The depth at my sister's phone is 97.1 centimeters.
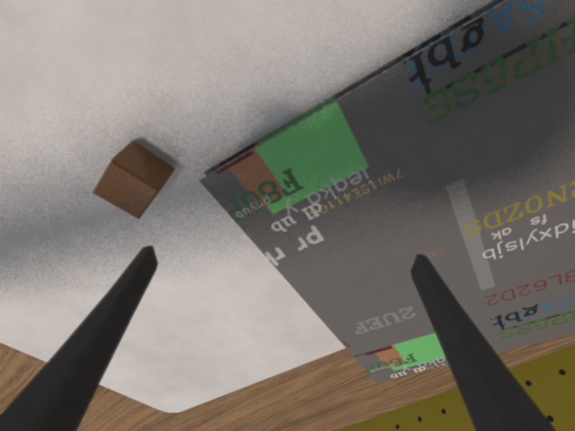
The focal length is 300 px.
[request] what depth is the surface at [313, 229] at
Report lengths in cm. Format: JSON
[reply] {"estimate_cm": 17.1}
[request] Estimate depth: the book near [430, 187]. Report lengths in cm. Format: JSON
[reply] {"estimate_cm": 15.4}
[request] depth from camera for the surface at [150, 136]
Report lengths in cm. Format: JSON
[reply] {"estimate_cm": 15.1}
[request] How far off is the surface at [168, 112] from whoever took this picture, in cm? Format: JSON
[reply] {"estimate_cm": 14.3}
